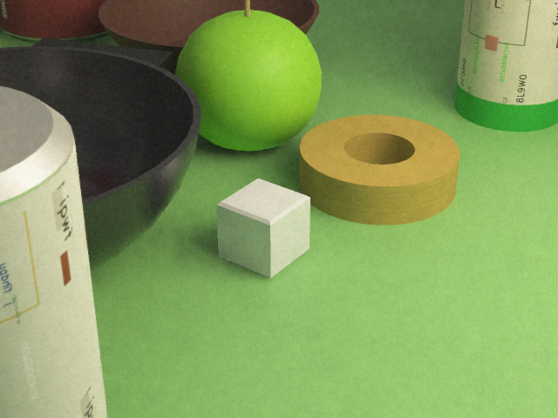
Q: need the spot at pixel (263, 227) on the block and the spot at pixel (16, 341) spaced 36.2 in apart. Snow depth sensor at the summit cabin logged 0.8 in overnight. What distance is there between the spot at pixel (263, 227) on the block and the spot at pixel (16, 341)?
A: about 6.6 in
